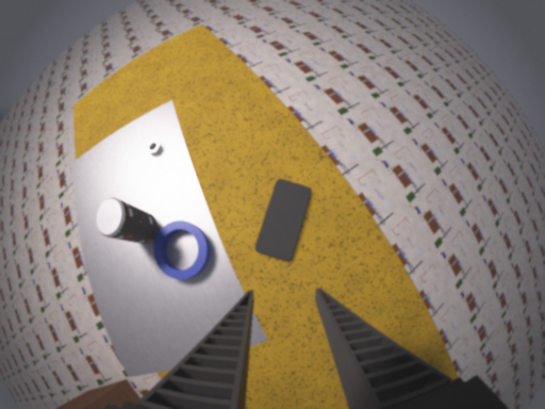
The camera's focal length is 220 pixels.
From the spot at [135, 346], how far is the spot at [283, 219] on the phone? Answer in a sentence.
From the spot at [283, 219] on the phone to the spot at [135, 346] it is 16.5 in.

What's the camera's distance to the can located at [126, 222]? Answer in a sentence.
The camera sees the can located at [126, 222] at a depth of 11.6 in.

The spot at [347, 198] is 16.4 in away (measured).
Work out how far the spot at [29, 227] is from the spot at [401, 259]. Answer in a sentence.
Between the spot at [29, 227] and the spot at [401, 259], the distance is 122.5 in.

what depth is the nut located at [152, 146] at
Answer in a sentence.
Along the camera's viewing axis, the nut located at [152, 146] is 17.4 in out.

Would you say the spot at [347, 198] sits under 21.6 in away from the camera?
Yep.

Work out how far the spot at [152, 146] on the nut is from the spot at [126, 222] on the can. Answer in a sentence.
Measured in 3D, the distance from the spot at [152, 146] on the nut to the spot at [126, 222] on the can is 8.9 in.

